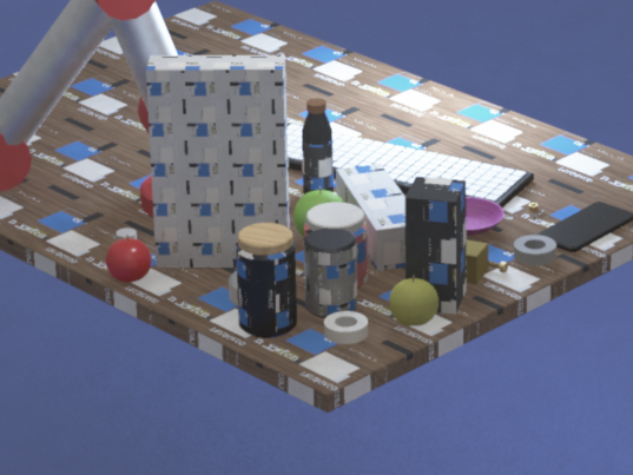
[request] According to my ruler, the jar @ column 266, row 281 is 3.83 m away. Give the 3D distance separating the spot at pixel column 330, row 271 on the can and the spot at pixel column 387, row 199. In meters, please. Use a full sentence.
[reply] A straight line from the spot at pixel column 330, row 271 on the can to the spot at pixel column 387, row 199 would be 0.26 m long.
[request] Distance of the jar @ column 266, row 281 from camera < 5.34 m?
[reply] yep
